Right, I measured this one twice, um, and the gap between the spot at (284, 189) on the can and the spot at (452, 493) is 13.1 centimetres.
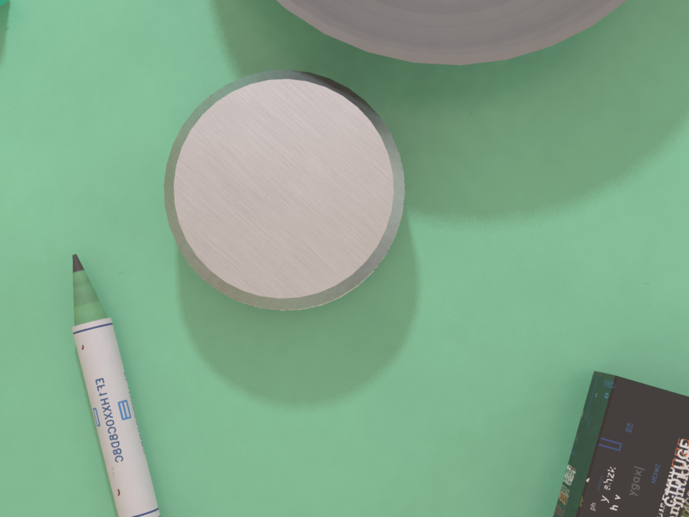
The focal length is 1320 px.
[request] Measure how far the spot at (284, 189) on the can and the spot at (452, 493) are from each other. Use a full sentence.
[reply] Measured point to point, the spot at (284, 189) on the can and the spot at (452, 493) are 13.1 centimetres apart.
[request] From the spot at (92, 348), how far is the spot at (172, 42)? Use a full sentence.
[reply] Taking depth into account, the spot at (92, 348) and the spot at (172, 42) are 11.9 centimetres apart.
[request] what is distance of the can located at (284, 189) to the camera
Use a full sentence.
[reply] The can located at (284, 189) has a depth from the camera of 46.4 centimetres.
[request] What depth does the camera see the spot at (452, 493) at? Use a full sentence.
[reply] The spot at (452, 493) has a depth from the camera of 49.5 centimetres.
